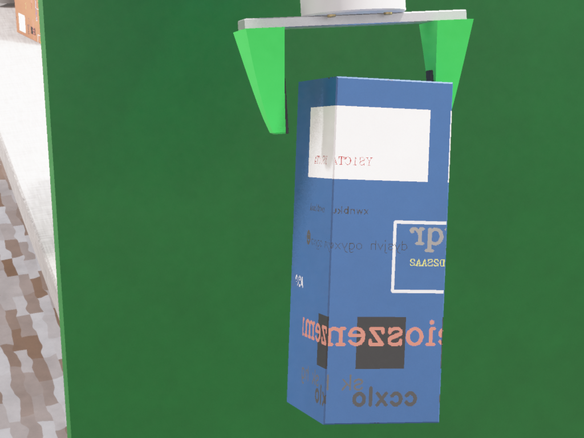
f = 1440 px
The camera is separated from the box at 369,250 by 802 millimetres.
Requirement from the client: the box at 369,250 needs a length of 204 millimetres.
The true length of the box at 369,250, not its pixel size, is 192 millimetres.
